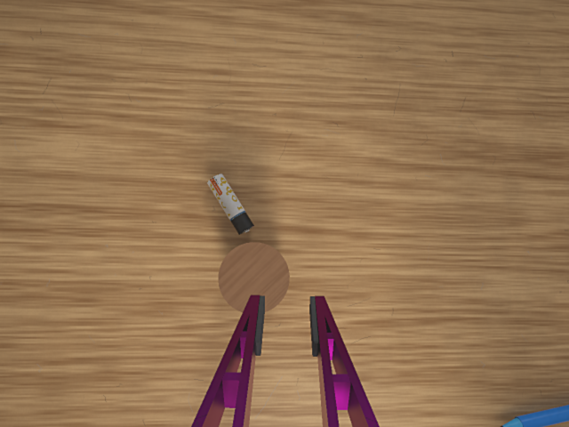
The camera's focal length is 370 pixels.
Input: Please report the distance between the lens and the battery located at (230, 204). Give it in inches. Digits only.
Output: 11.7
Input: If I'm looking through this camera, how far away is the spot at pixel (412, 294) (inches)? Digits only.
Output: 12.4
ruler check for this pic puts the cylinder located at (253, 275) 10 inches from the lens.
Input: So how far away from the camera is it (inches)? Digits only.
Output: 10
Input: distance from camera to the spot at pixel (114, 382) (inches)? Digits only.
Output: 12
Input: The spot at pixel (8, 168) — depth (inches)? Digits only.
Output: 12.4
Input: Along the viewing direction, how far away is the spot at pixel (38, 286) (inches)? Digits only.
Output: 12.1
